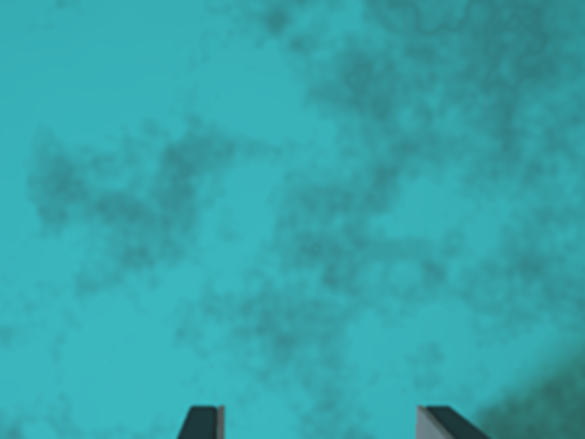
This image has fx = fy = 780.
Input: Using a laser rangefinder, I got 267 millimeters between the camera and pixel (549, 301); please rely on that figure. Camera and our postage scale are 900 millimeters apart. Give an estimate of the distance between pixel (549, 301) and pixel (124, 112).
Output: 153 millimeters
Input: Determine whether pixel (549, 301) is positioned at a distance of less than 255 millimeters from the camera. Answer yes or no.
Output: no
